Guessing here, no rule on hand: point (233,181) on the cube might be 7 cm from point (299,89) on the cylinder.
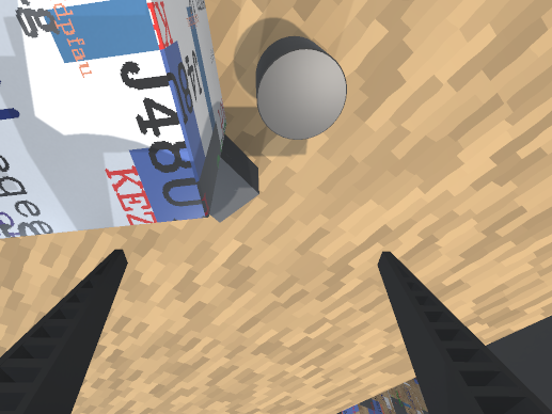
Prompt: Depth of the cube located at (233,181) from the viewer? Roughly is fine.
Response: 15 cm

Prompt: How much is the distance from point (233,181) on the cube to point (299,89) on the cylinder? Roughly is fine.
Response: 6 cm

